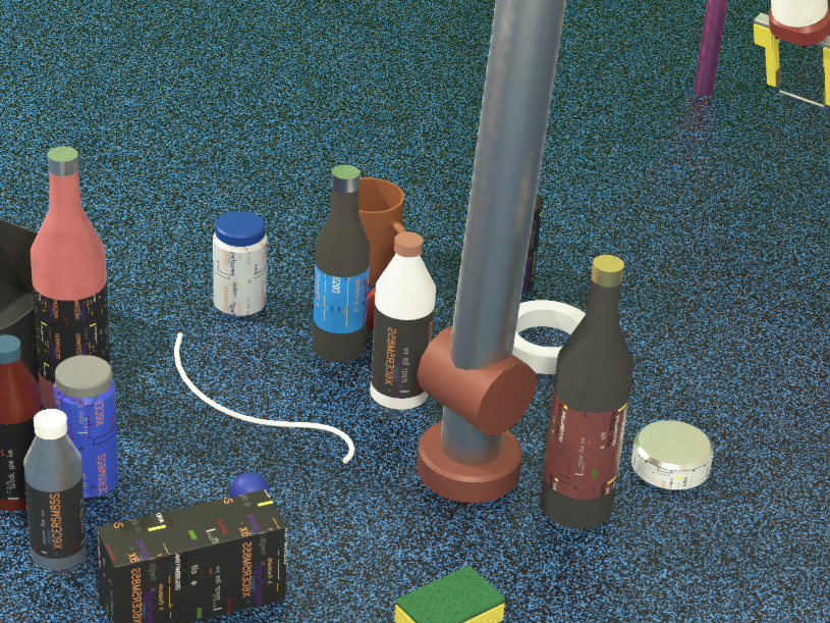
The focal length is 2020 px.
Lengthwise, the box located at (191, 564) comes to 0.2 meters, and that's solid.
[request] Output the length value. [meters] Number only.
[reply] 0.2
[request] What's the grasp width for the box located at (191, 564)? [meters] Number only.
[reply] 0.12
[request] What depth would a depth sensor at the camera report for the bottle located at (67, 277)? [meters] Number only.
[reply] 2.3
